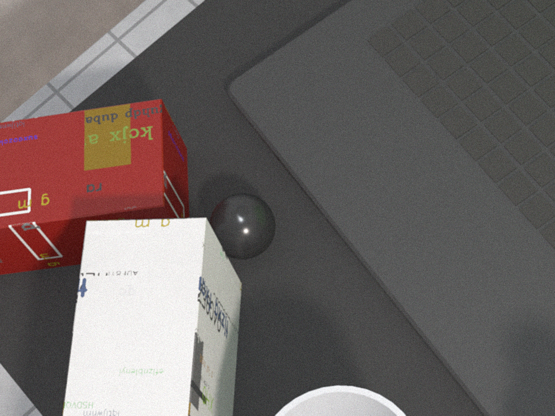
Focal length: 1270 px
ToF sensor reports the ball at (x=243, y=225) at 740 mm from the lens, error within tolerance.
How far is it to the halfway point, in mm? 370 mm
